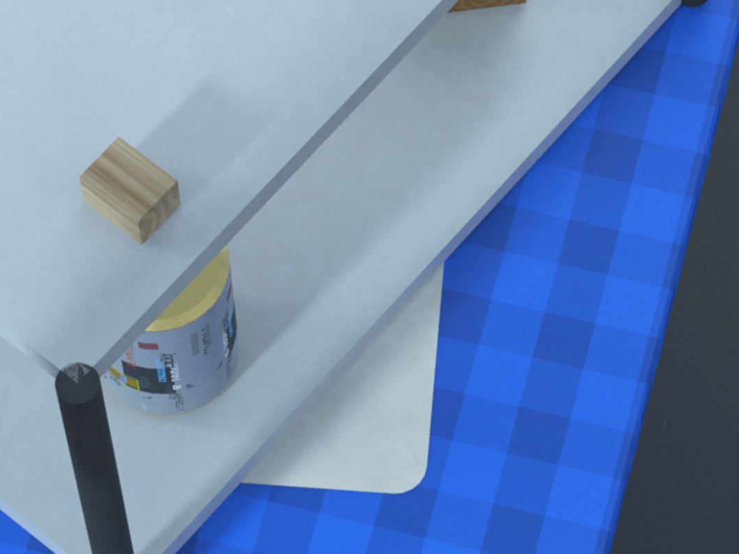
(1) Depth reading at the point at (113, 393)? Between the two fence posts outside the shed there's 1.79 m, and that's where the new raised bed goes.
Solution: Around 1.92 m.
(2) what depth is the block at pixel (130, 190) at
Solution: Roughly 1.66 m.
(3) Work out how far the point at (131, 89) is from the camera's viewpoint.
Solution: Maybe 1.71 m.
